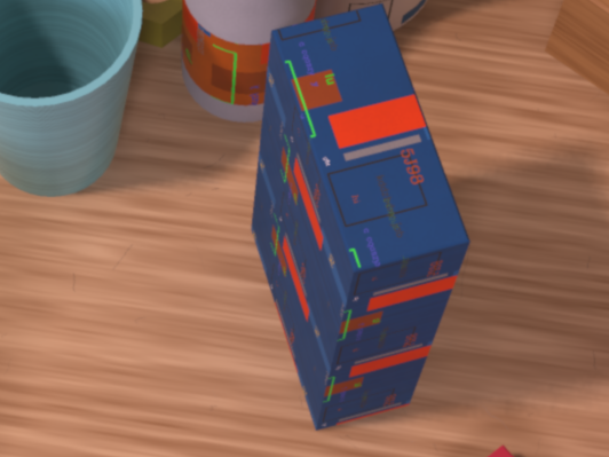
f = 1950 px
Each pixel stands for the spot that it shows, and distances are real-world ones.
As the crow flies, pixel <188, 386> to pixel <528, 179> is 16 centimeters.
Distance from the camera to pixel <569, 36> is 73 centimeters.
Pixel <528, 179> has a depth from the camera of 73 centimeters.
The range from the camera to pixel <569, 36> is 73 centimeters.
